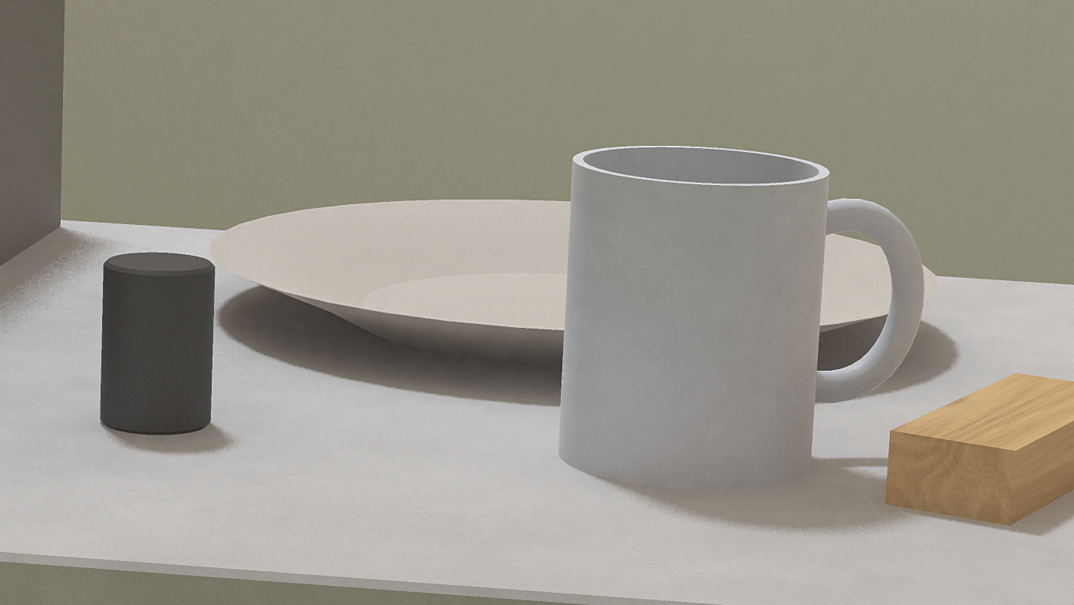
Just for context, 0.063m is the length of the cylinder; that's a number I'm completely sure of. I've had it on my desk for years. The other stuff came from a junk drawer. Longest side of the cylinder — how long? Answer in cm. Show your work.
Real size ≈ 6.3 cm (your figure)
There's nothing to calculate: the length is 6.3 cm.
